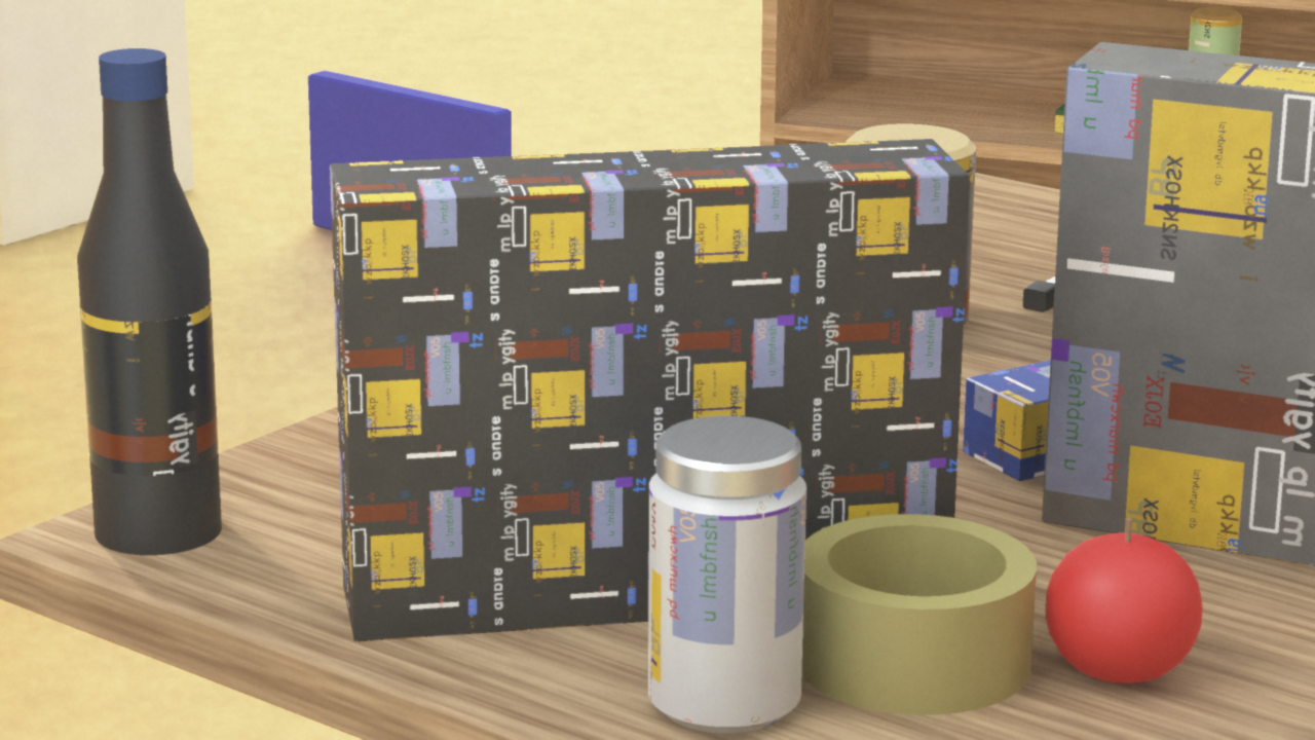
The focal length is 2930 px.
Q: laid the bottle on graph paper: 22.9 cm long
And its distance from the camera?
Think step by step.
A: Actual size ≈ 22.9 cm (given)
Endpoints: (132, 48), (158, 554)
Size in the image = √((158 − 132)² + (554 − 48)²) = 507 px
Depth = focal length × actual size / size in the image = 2930 × 22.9 / 507 = 132.3 cm
